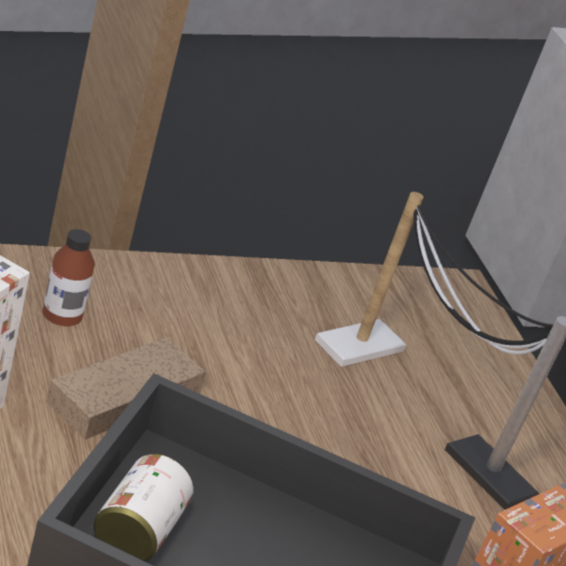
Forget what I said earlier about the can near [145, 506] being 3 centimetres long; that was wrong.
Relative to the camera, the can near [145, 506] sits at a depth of 154 centimetres.
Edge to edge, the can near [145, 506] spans 7 centimetres.
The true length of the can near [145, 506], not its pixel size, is 12 centimetres.
